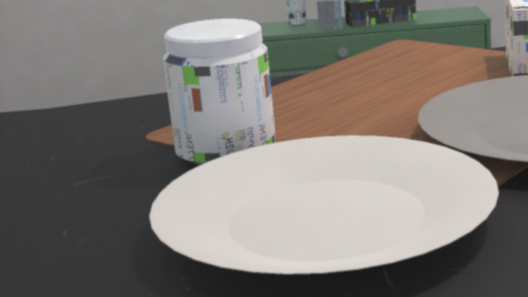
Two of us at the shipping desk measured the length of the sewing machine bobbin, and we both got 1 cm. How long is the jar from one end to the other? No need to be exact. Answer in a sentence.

I make the jar about 11 cm.

